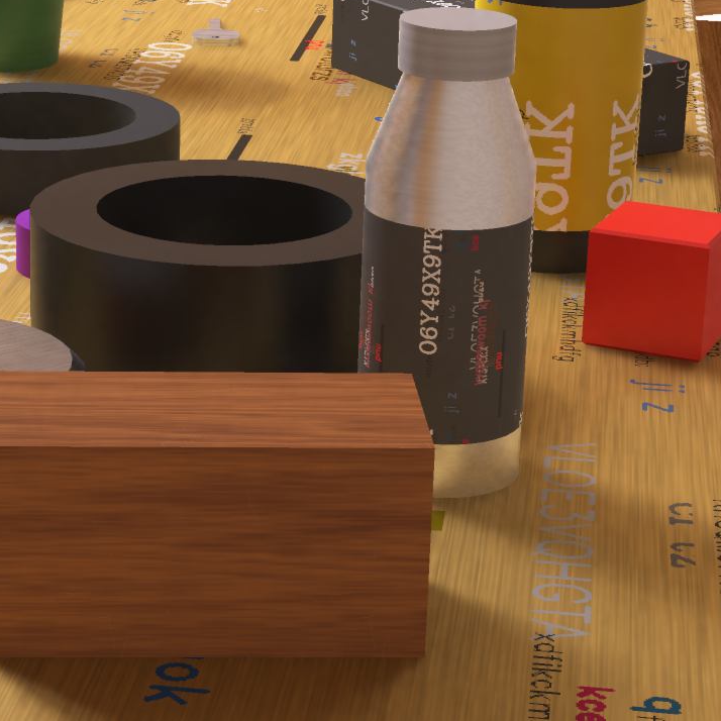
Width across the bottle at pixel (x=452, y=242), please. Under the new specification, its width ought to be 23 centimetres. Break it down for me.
Depth ≈ 62.8 cm
Endpoints: (362, 248), (531, 256)
Size in the image = sqrt((531 - 362)^2 + (256 - 248)^2) = 169 px
Focal length ≈ 2430 px
Actual size = depth * size in the image / focal length = 62.8 * 169 / 2430 = 4.4 cm
